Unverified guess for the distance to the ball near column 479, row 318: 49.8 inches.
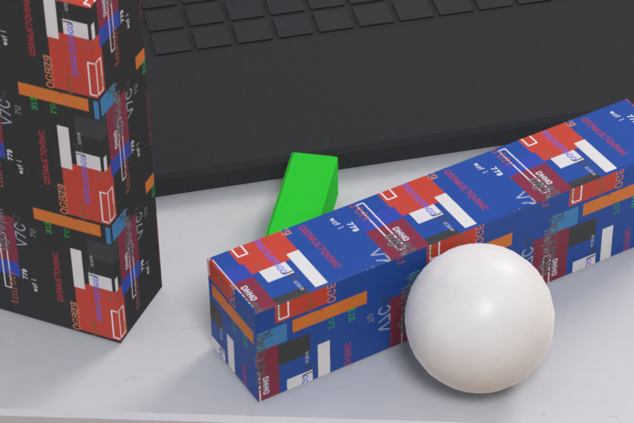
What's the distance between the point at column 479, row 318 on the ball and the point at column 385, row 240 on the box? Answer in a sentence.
The 3D distance between the point at column 479, row 318 on the ball and the point at column 385, row 240 on the box comes to 2.2 inches.

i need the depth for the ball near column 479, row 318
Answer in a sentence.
Relative to the camera, the ball near column 479, row 318 sits at a depth of 32.5 inches.

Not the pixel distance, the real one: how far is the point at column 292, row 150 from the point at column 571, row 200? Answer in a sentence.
Taking depth into account, the point at column 292, row 150 and the point at column 571, row 200 are 5.3 inches apart.

